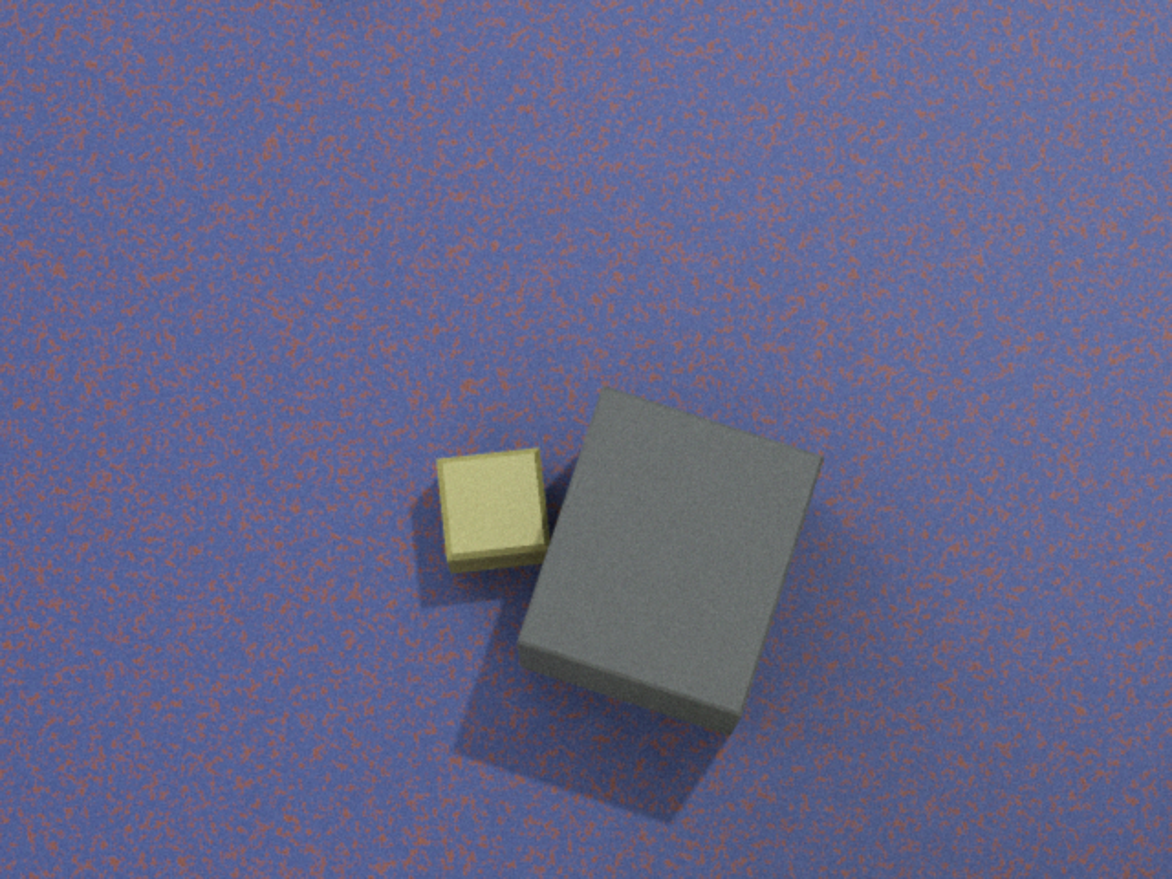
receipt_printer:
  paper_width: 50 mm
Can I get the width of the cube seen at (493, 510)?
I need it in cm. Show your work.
Depth ≈ 68.8 cm
Edges: (443, 516), (544, 505)
Size in pixels = √((544 − 443)² + (516 − 505)²) = 102 px
Focal length ≈ 3020 px
Real size = depth × size in pixels / focal length = 68.8 × 102 / 3020 = 2.3 cm
